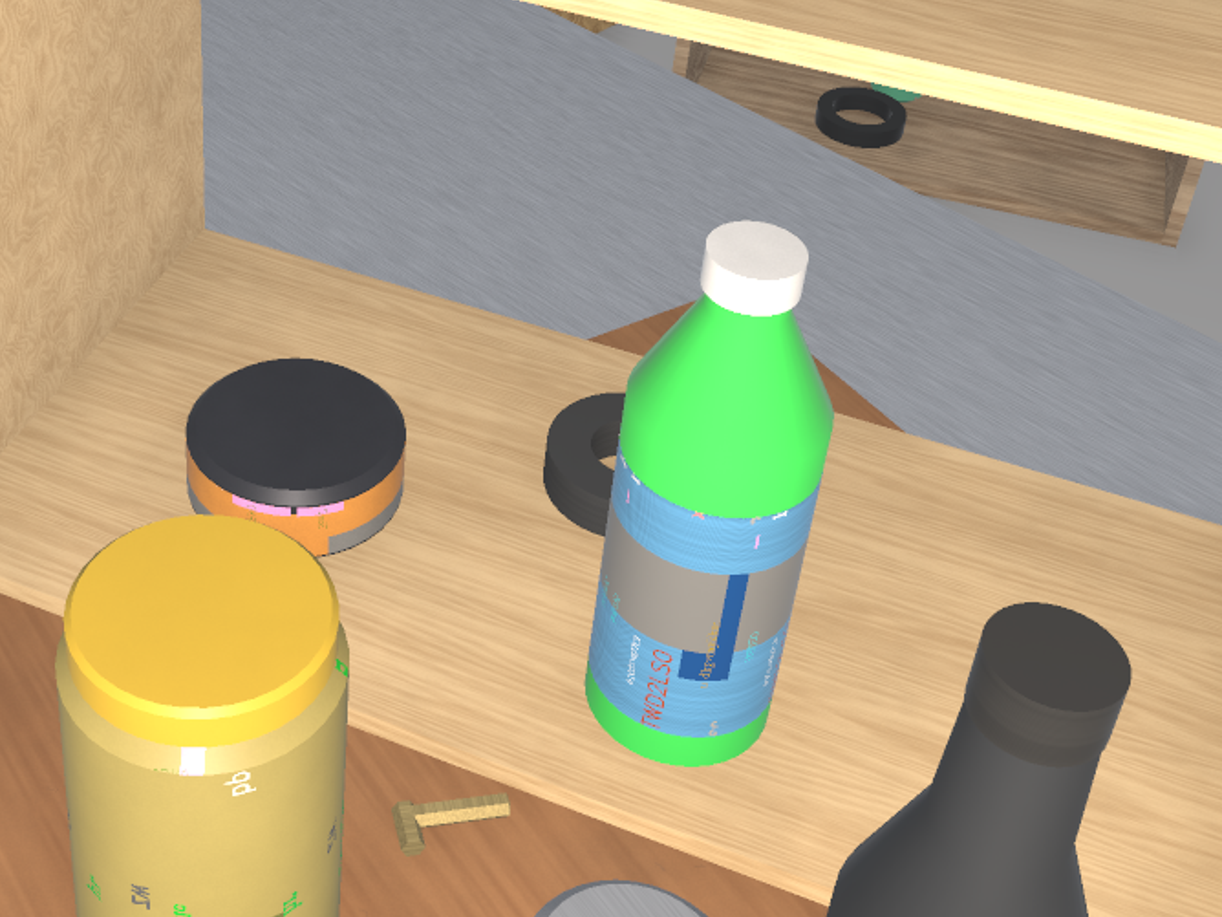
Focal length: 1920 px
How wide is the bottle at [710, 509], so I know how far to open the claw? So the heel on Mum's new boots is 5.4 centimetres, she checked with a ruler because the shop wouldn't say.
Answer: about 6.1 centimetres
